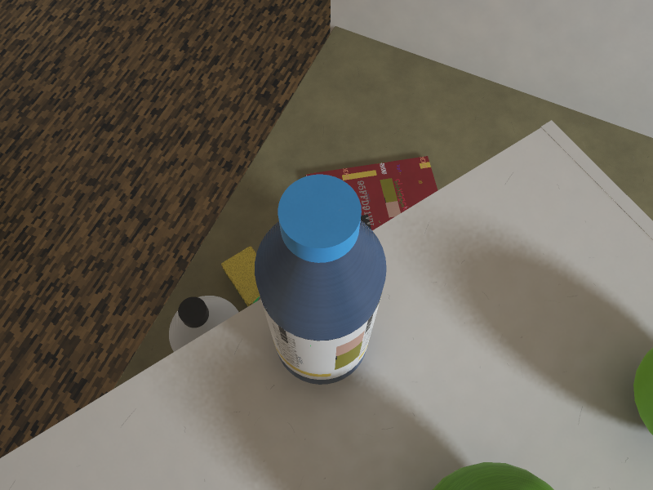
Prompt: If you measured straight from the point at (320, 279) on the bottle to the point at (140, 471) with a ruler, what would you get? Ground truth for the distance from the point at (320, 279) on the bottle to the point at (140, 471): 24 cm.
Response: That's given as 24 cm.

